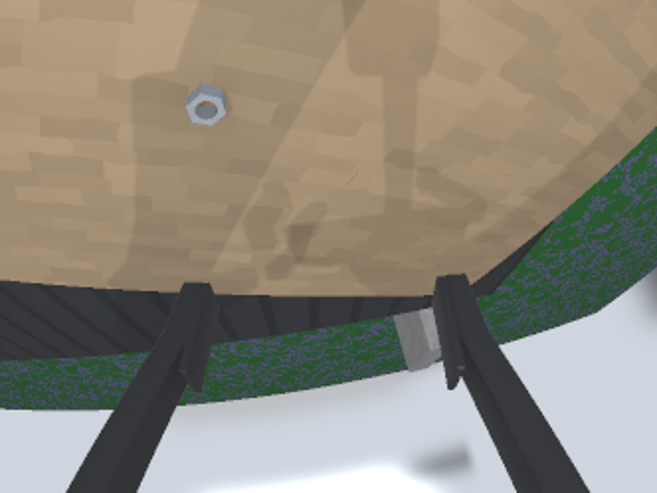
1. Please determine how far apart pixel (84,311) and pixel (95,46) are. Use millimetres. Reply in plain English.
Close to 273 mm.
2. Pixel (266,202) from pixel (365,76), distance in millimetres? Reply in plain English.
Looks like 101 mm.
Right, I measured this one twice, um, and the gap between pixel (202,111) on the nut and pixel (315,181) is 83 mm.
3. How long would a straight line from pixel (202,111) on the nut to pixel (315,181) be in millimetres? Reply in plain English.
It's 83 mm, as stated.
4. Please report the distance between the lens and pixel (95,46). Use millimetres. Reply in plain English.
The depth is 123 mm.
